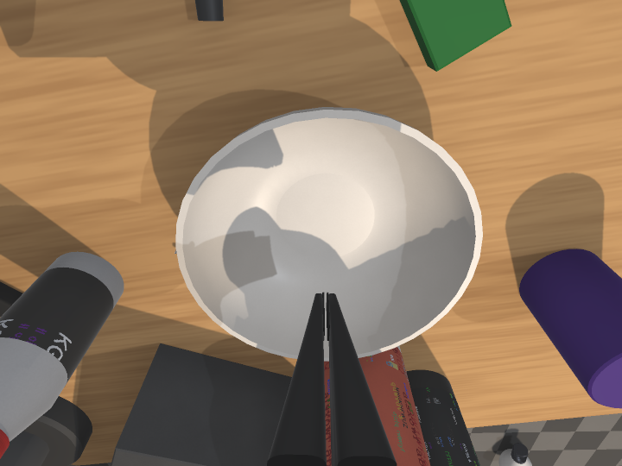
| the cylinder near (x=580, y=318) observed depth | 186 millimeters. |
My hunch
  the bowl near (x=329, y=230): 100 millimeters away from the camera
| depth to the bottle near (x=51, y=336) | 174 millimeters. |
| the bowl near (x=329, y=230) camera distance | 208 millimeters. |
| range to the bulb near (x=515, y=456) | 318 millimeters. |
